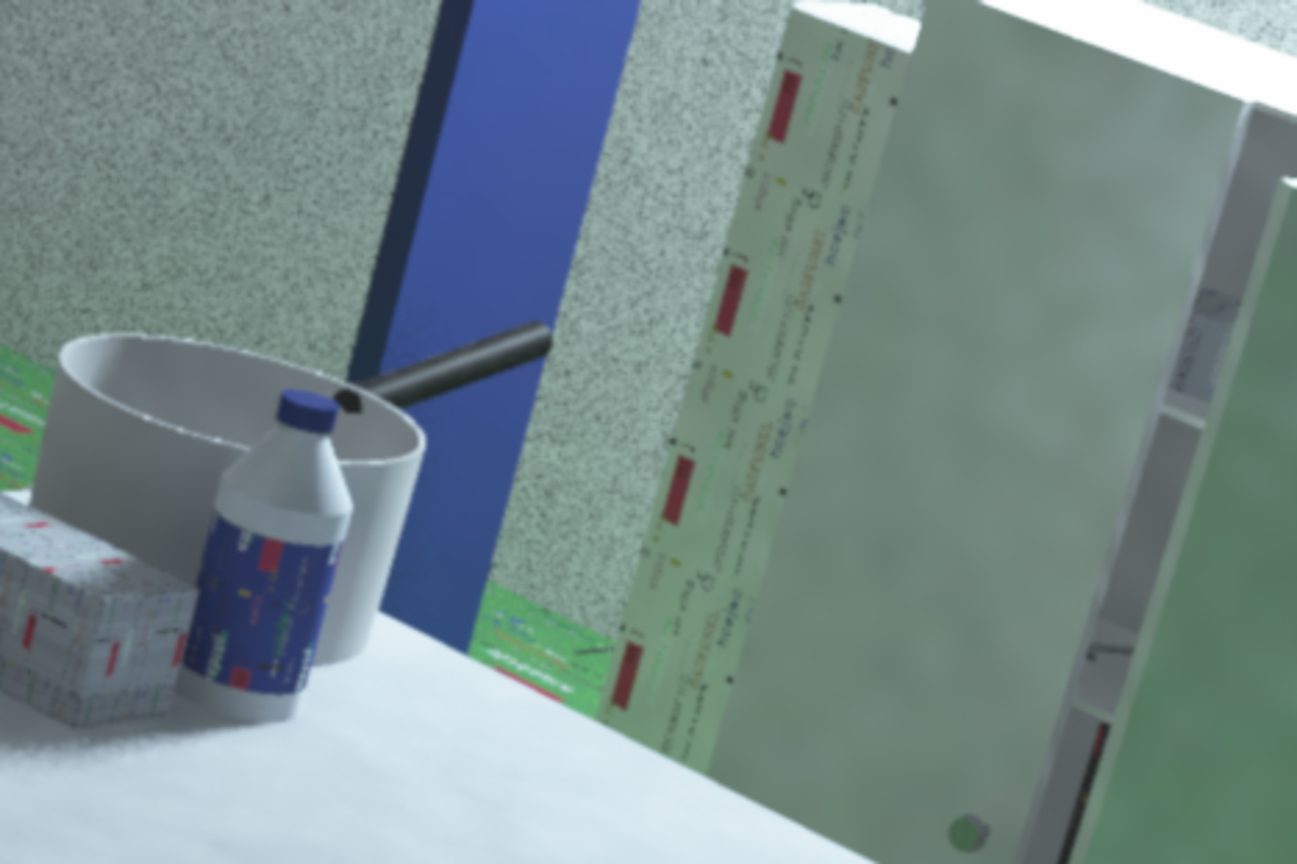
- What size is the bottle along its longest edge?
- 0.17 m
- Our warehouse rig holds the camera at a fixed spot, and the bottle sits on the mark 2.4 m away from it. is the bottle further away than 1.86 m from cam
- yes
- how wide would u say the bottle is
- 0.06 m
